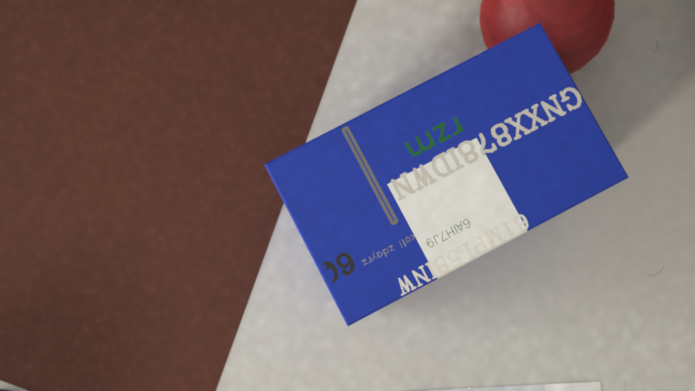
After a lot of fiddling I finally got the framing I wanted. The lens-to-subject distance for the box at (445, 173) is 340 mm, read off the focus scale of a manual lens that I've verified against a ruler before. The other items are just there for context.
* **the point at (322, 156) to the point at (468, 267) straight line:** 158 mm
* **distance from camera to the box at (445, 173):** 340 mm
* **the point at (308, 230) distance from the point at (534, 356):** 198 mm
